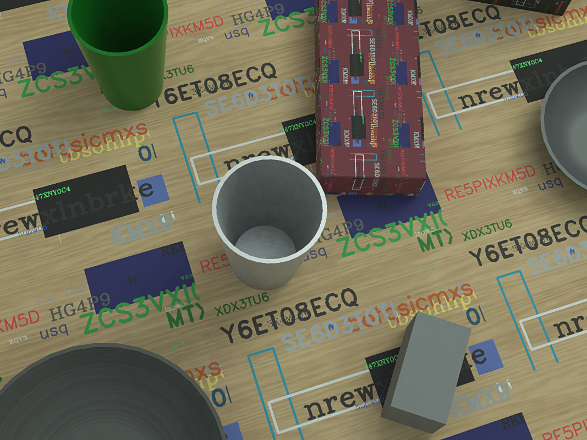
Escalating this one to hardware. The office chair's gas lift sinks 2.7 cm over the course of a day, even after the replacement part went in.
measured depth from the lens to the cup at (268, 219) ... 78.7 cm
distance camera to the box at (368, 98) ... 80.3 cm
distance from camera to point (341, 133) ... 79 cm
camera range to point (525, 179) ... 83 cm
